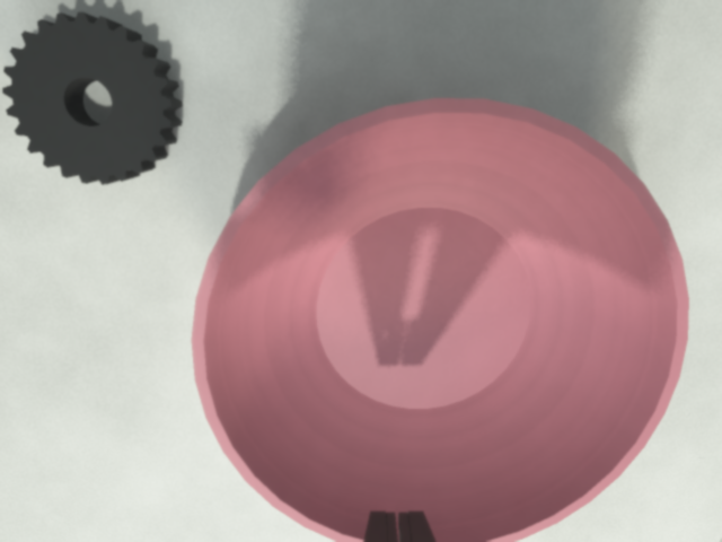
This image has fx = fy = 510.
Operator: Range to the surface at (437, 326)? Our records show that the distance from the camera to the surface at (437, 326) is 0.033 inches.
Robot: About 6.3 inches, going by the photo. Is 0.033 inches a typo?
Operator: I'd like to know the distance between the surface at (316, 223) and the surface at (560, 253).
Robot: About 2.8 inches.
